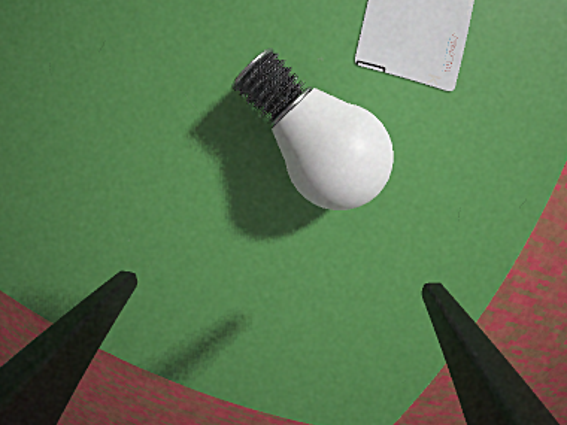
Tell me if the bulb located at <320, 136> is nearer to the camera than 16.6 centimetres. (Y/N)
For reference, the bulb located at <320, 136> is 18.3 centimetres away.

N

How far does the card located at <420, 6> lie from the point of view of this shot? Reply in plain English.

The depth is 19.9 centimetres.

